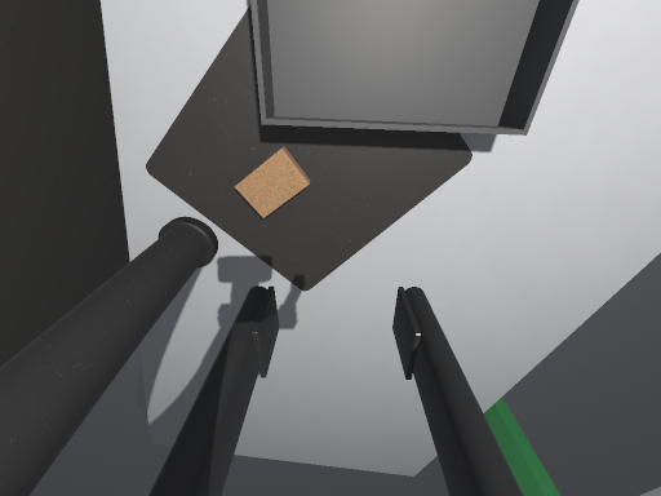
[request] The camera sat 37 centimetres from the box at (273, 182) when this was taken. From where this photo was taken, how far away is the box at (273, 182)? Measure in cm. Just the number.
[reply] 37
